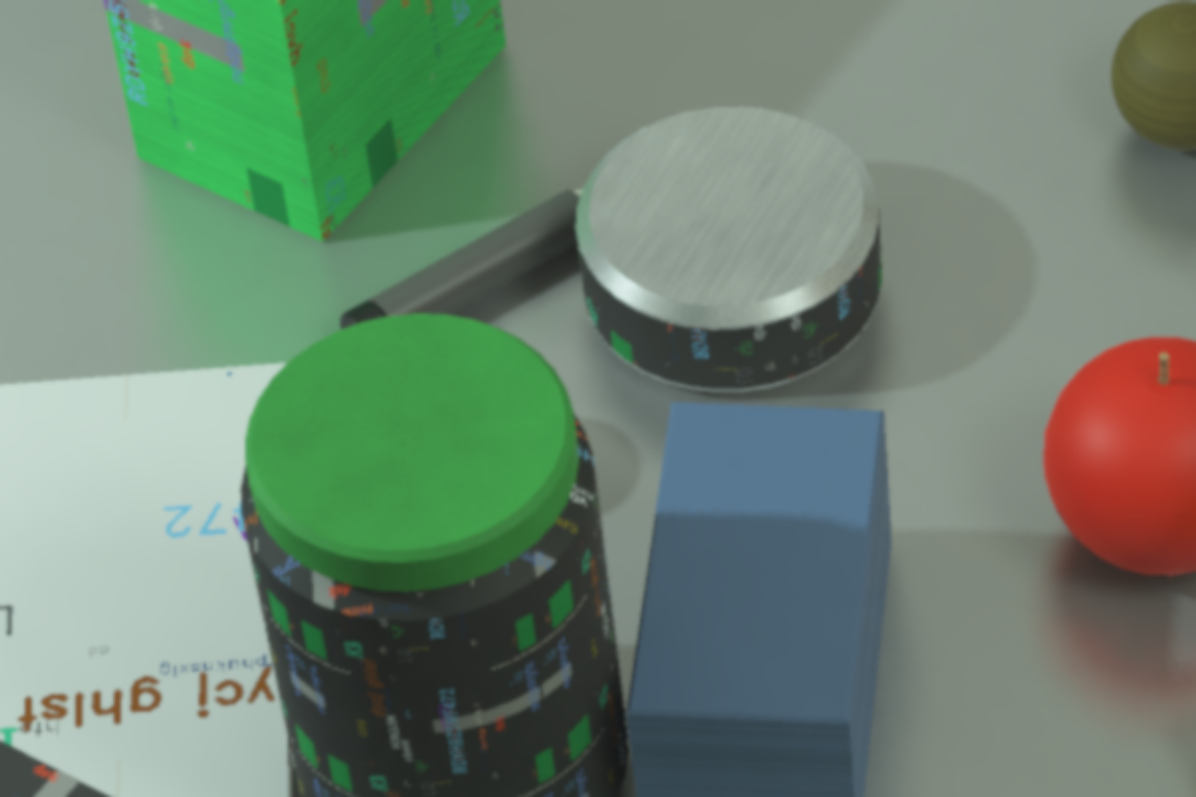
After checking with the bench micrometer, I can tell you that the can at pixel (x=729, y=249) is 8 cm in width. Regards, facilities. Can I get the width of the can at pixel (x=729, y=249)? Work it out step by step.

True size = 8.0 cm (given)
There's nothing to calculate: the width is 8.0 cm.
